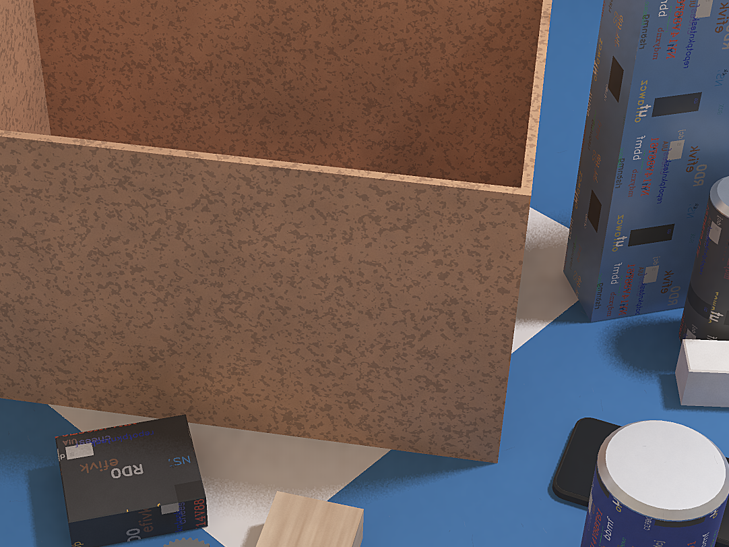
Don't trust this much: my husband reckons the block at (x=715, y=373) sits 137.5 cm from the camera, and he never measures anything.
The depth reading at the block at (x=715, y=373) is 99.7 cm.
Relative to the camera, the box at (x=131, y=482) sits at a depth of 91.5 cm.
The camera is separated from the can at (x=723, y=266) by 99.1 cm.
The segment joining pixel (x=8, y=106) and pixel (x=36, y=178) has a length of 26.6 cm.
